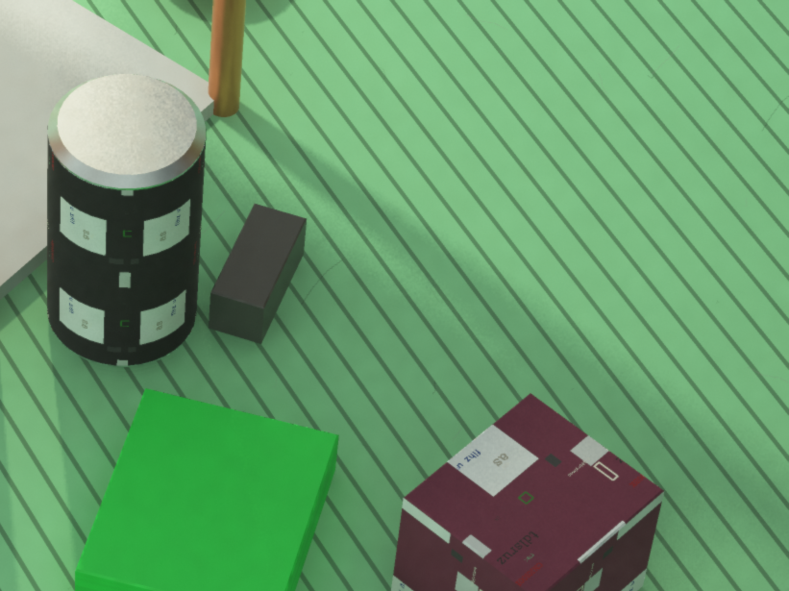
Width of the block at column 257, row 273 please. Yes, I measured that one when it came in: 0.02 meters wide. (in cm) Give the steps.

Actual size = 2.0 cm, as given
No estimate is needed, so the answer is 2.0 cm.
